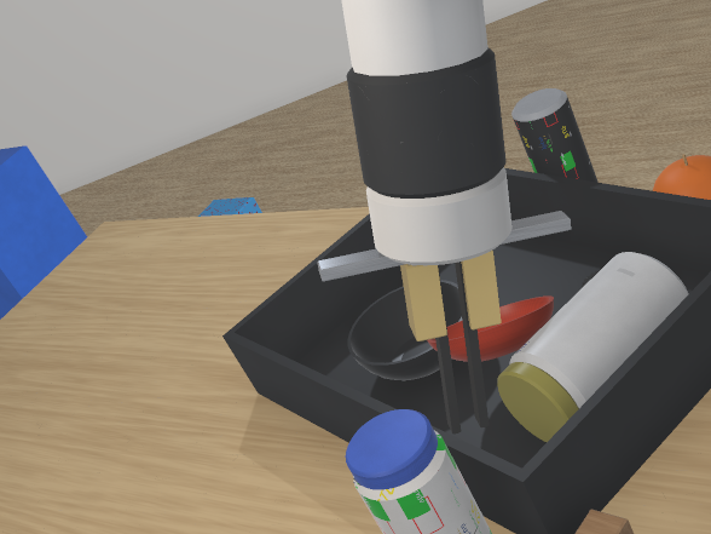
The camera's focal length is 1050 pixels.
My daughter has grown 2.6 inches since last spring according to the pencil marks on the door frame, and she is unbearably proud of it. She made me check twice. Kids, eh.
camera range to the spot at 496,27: 155 inches
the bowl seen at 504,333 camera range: 31 inches
